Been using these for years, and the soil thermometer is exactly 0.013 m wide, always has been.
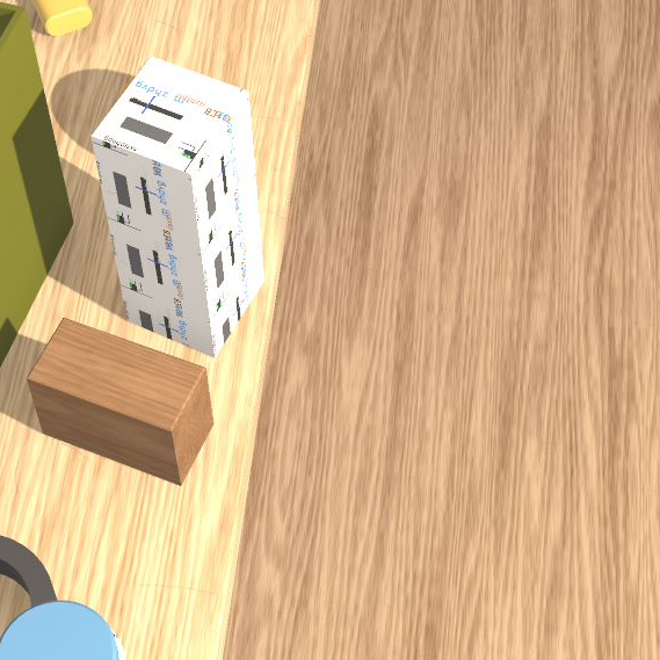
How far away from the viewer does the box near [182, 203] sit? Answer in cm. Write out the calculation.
Actual size ≈ 10.0 cm
Endpoints: (106, 213), (257, 200)
Apparent size = √((257 - 106)² + (213 - 200)²) = 152 px
Focal length ≈ 1730 px
Distance from the camera = focal length × actual size / apparent size = 1730 × 10.0 / 152 = 113.8 cm
